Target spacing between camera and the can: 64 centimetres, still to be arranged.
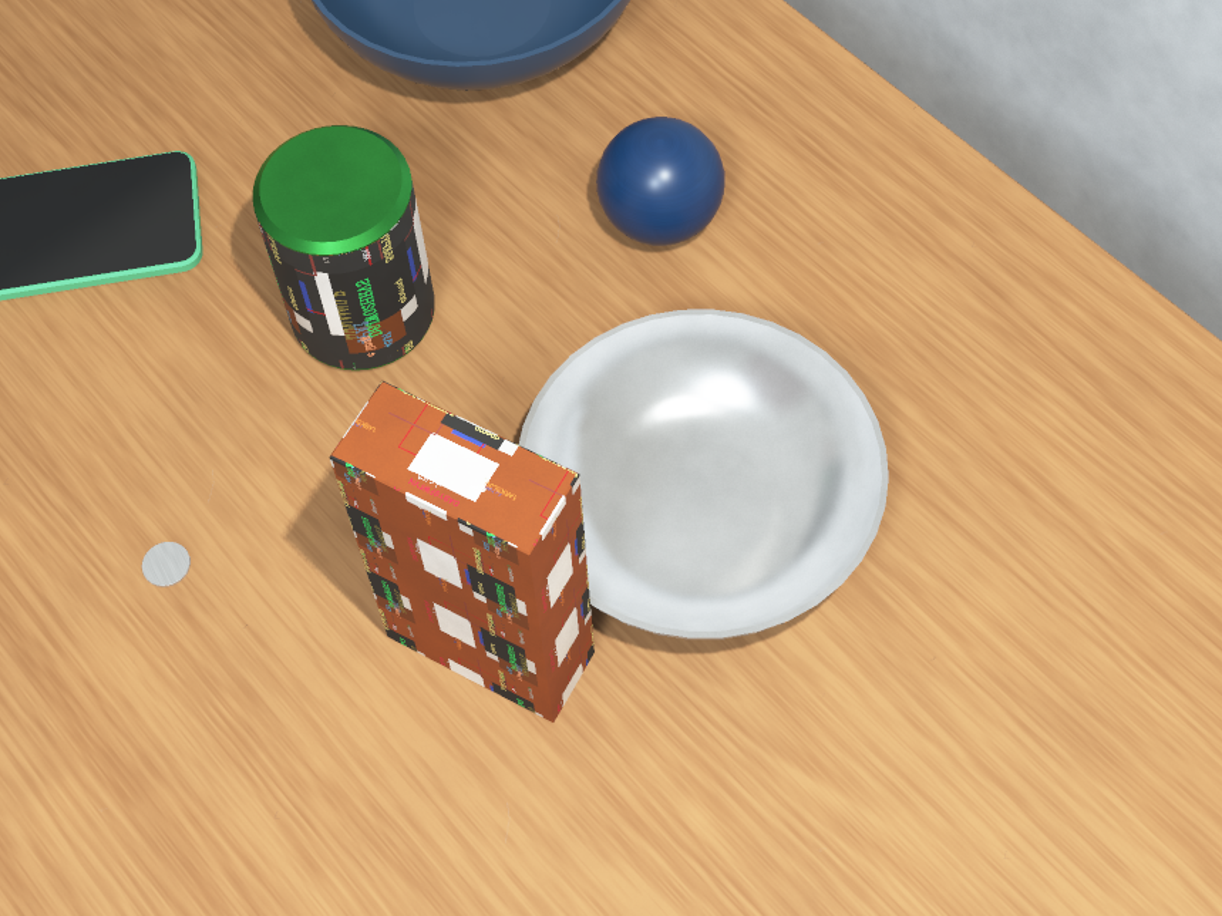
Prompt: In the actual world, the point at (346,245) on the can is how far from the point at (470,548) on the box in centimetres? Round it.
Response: 19 centimetres

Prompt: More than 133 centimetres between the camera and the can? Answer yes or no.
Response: no

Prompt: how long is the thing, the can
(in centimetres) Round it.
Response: 12 centimetres

